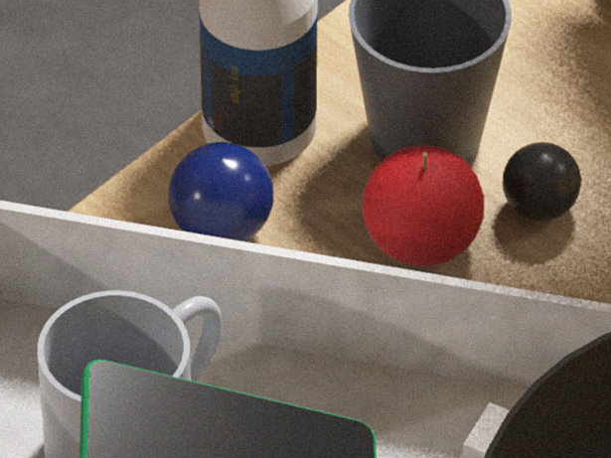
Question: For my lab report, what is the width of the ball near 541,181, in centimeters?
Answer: 4cm

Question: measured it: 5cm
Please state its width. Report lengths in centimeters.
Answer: 5cm

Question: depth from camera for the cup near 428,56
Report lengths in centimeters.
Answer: 270cm

